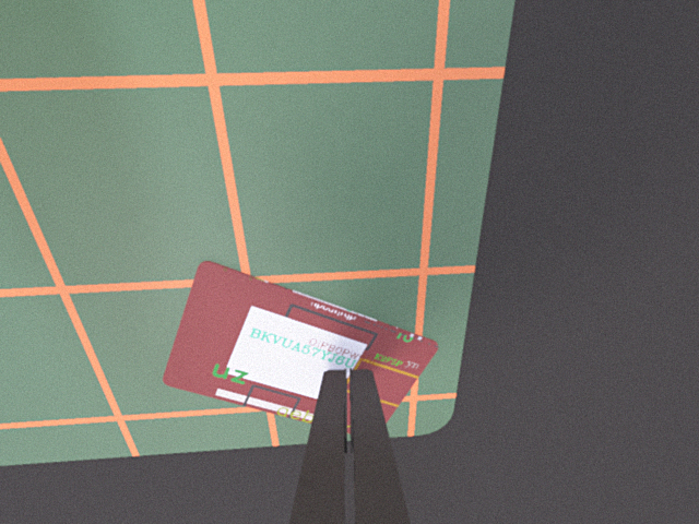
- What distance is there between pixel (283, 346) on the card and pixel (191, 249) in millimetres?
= 44
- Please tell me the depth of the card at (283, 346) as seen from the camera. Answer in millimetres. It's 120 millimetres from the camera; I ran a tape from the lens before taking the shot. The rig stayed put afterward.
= 120
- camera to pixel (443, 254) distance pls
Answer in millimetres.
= 109
